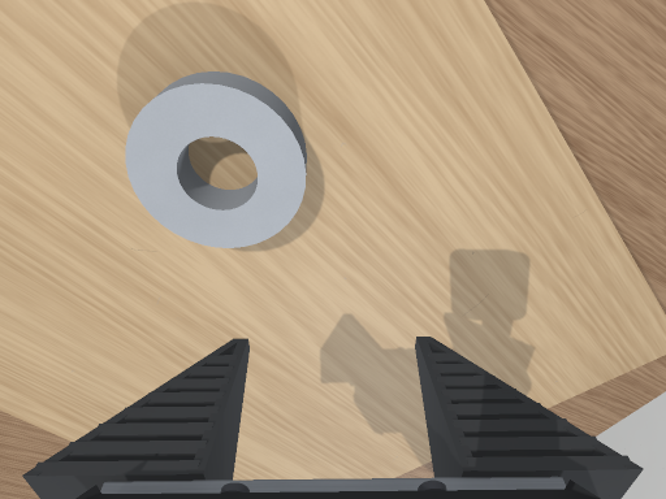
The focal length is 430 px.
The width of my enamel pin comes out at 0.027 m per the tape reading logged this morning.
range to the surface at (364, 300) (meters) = 0.238
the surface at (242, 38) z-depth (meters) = 0.162
